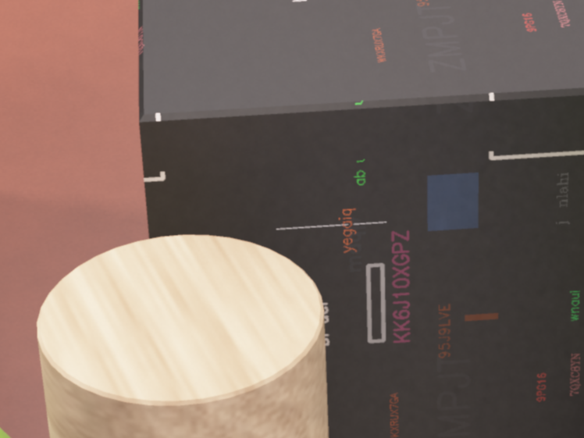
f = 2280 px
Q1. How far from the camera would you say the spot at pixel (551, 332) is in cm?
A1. 36.1

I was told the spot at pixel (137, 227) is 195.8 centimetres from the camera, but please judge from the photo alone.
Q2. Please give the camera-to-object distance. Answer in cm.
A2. 48.6

